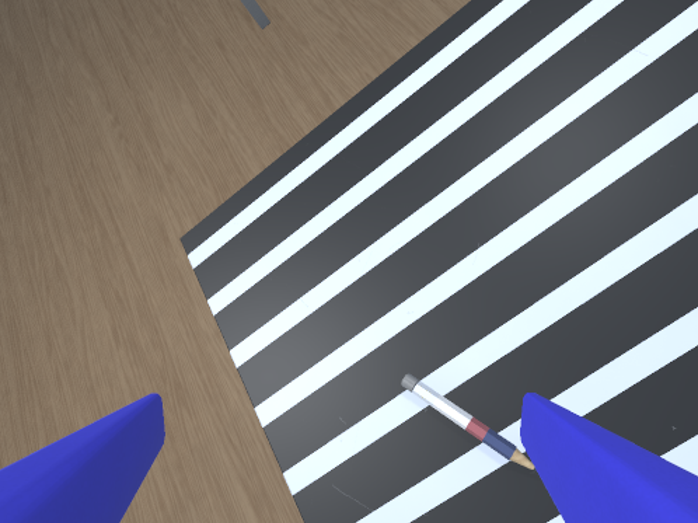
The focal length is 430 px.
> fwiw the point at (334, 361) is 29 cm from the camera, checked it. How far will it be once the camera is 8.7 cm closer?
20.3 cm
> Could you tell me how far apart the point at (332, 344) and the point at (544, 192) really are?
16.9 cm
